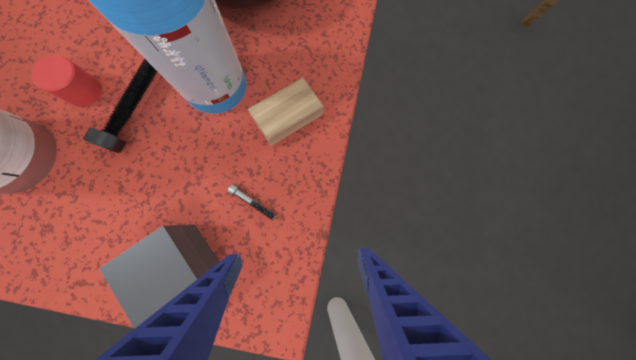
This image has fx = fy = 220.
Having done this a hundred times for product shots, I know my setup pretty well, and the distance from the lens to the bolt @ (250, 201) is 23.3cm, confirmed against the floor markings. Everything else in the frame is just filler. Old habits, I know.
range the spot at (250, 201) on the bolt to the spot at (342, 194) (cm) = 127.6
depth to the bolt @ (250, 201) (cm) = 23.3
